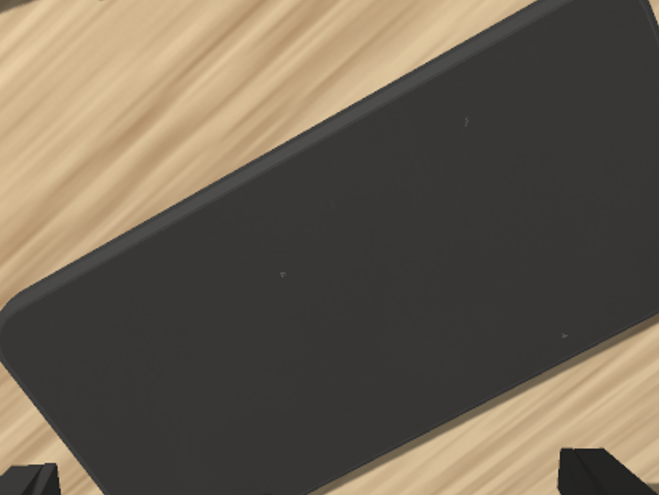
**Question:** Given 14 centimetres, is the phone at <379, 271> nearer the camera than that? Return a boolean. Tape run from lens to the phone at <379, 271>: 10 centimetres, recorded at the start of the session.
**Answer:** true

